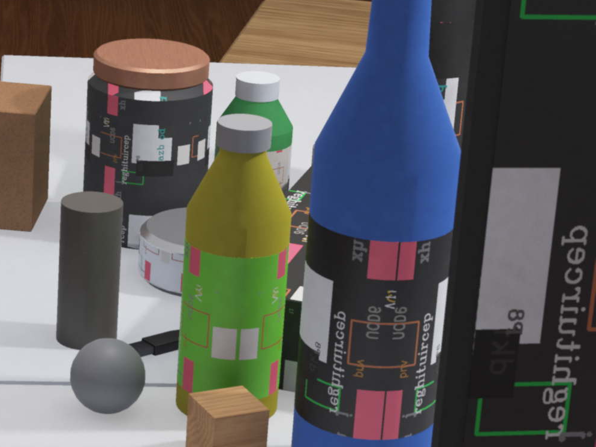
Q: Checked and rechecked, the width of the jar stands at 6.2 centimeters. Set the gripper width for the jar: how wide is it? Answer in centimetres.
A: 6.2 cm
